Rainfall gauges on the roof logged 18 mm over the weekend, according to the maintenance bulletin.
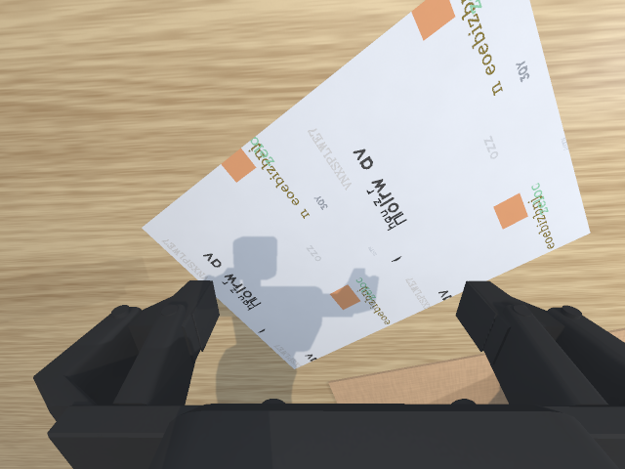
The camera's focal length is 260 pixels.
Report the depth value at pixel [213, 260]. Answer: 226 mm
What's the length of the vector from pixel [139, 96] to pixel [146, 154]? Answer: 38 mm
